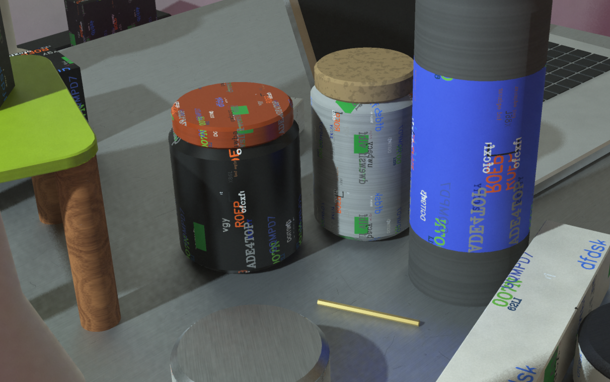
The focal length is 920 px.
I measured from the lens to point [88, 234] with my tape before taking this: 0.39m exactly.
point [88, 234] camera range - 0.39m
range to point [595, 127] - 0.57m
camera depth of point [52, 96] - 0.42m
